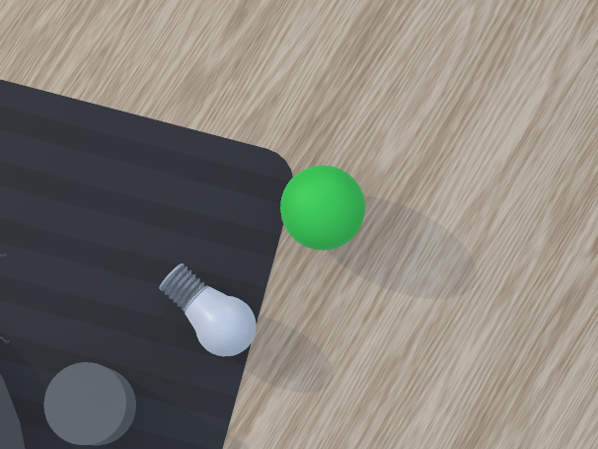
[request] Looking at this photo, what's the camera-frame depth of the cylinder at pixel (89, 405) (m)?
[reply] About 0.6 m.
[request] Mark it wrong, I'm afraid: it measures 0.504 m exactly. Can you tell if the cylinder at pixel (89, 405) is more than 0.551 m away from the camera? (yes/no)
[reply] No.
